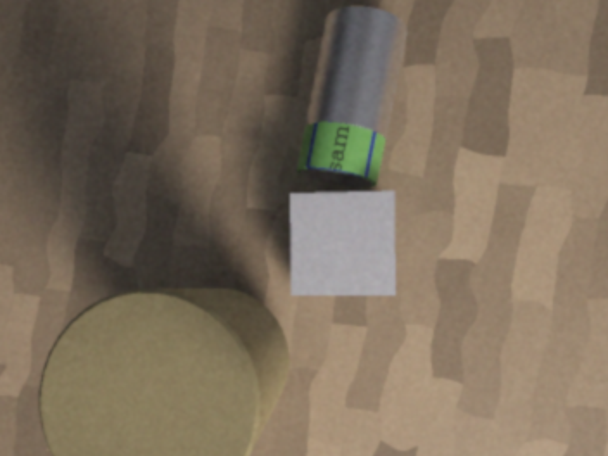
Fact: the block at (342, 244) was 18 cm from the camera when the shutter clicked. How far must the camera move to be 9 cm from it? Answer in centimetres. 9 cm.
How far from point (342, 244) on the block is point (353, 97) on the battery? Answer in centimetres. 4.5 cm.
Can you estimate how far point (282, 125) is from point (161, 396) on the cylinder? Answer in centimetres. 11.8 cm.
